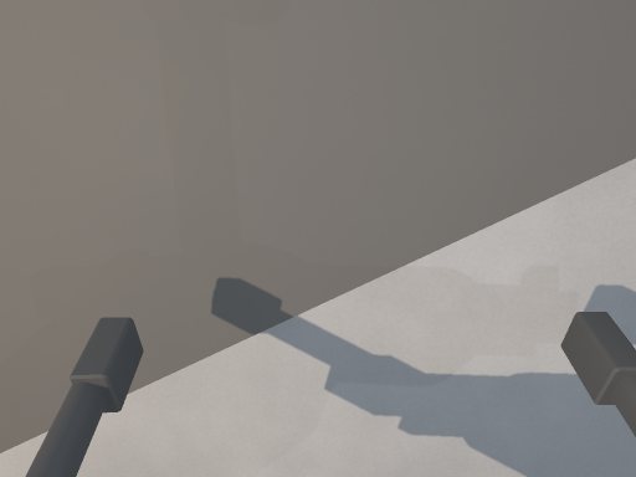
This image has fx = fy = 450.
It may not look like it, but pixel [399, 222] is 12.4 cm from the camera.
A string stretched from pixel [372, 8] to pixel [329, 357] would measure 9.8 cm.
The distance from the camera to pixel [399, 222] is 12.4 cm.
